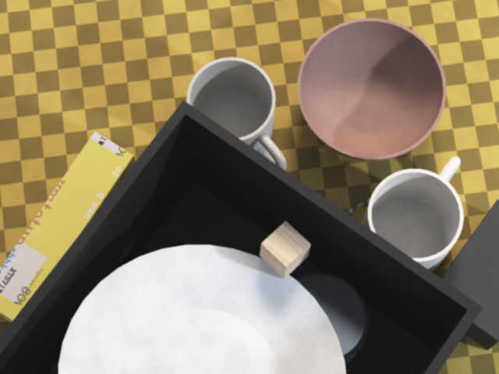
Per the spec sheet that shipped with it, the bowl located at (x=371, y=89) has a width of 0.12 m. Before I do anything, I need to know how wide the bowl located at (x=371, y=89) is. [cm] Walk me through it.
Actual size ≈ 12.0 cm (as stated)
No estimate is needed, so the answer is 12.0 cm.
